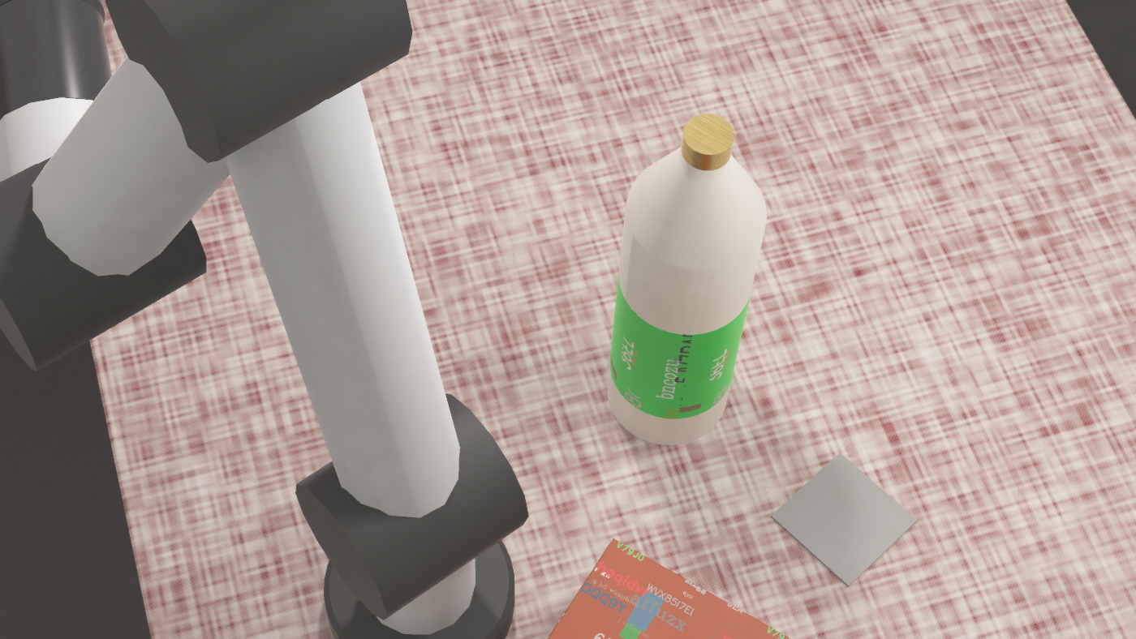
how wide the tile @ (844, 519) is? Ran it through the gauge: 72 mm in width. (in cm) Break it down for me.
Actual size: about 7.2 cm (your figure)
No estimate is needed, so the answer is 7.2 cm.
